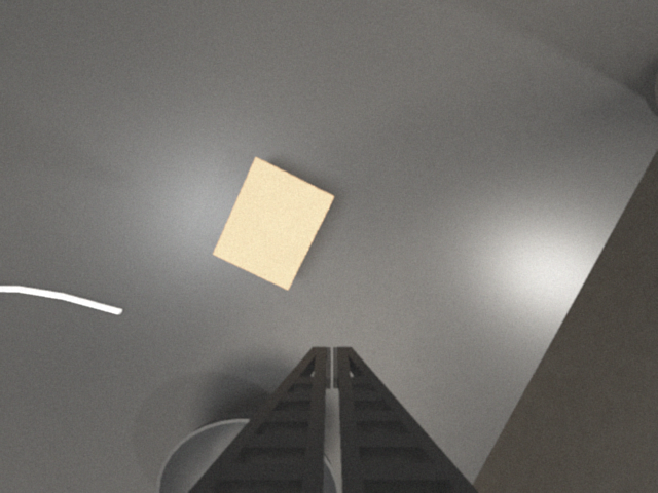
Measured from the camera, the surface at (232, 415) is 0.271 metres away.
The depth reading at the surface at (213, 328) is 0.3 metres.
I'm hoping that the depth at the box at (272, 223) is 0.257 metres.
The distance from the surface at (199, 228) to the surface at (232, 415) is 0.167 metres.
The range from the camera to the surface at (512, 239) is 0.283 metres.
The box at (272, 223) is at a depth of 0.248 metres.
